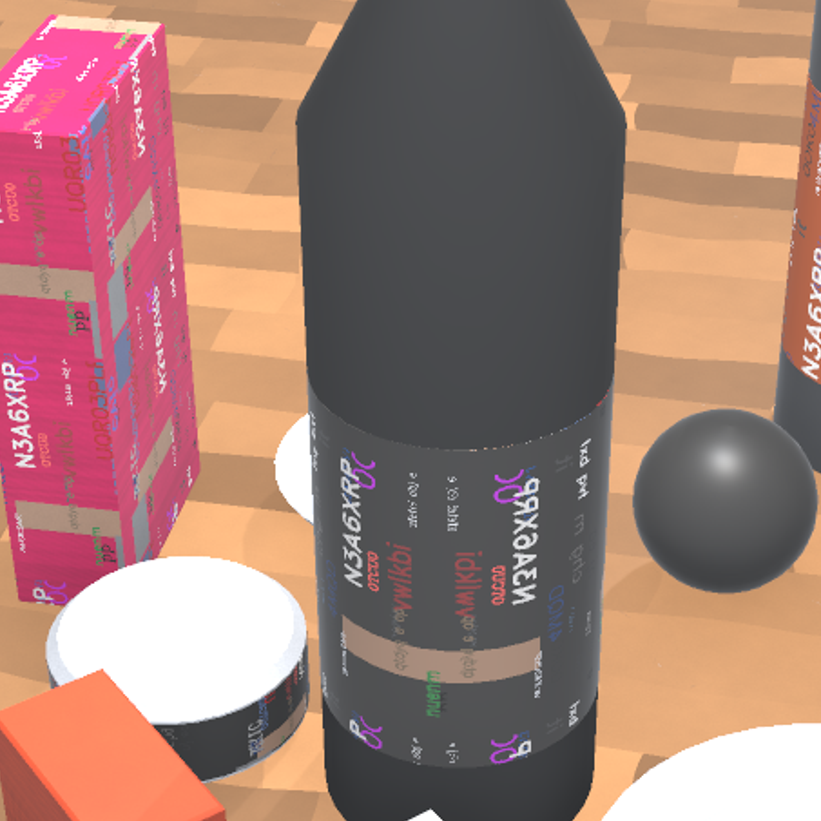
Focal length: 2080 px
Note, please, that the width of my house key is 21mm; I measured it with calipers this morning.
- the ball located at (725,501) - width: 65mm
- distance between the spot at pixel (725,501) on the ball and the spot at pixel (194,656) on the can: 189mm
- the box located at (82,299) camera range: 673mm
